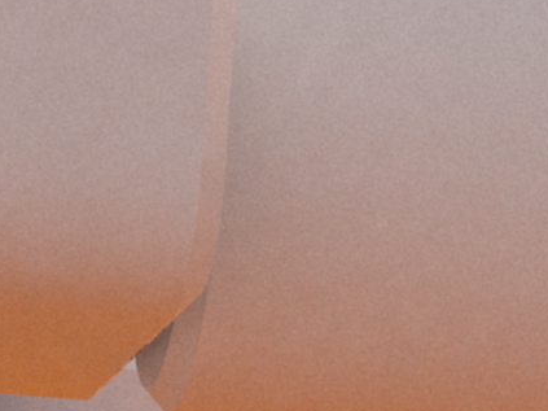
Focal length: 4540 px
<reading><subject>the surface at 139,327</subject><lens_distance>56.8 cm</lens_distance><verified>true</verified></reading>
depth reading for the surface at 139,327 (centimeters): 56.8
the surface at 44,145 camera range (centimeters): 54.1
